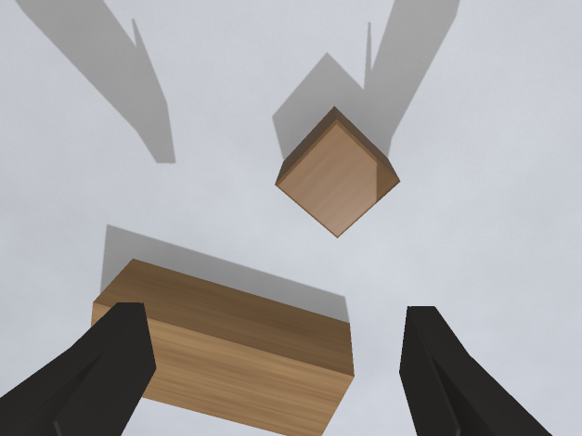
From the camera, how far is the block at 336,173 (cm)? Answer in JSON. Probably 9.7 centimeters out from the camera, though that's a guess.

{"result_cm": 12.1}

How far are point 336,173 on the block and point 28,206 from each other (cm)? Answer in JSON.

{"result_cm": 14.4}

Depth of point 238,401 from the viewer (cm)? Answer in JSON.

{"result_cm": 16.6}

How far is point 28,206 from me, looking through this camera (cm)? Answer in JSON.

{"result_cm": 17.1}

